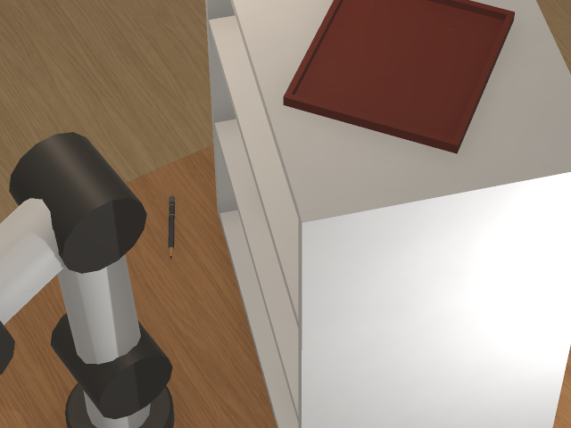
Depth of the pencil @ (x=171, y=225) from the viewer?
7.9 feet
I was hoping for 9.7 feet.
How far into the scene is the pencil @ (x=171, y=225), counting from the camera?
7.9 feet
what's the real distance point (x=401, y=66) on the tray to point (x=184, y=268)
2.2 feet
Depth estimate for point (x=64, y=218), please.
5.9 feet
